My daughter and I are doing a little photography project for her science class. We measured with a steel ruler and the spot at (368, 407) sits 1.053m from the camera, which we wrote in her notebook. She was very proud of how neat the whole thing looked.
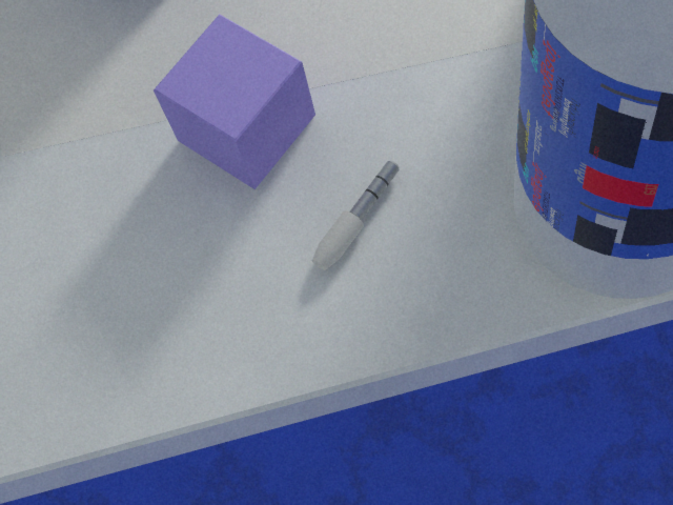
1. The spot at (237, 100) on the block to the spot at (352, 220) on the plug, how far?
0.052m
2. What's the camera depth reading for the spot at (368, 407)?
1.053m
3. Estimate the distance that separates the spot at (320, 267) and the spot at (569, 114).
0.118m
